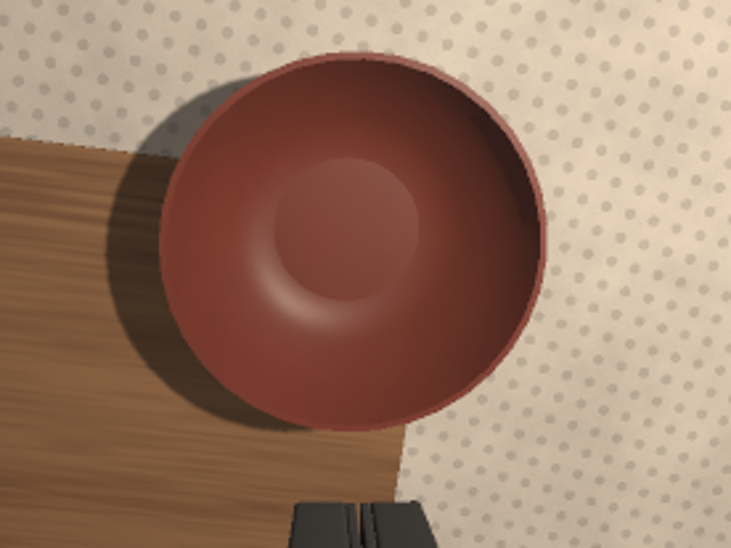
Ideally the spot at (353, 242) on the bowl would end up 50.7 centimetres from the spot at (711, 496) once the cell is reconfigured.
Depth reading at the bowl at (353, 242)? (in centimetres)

Around 36.8 centimetres.

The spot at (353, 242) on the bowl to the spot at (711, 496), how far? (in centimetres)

Around 23.4 centimetres.

